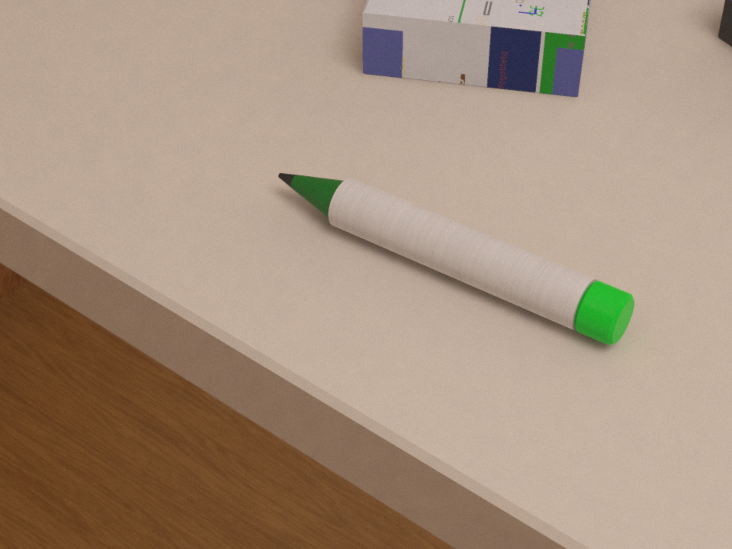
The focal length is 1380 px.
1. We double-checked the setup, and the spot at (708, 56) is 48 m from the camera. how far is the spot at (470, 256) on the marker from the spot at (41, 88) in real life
~17.1 centimeters
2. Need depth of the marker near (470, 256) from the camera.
~38.2 centimeters
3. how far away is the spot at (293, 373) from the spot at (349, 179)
~6.7 centimeters
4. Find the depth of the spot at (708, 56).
That 48 m doesn't fit this picture. I'd estimate 48 centimeters.
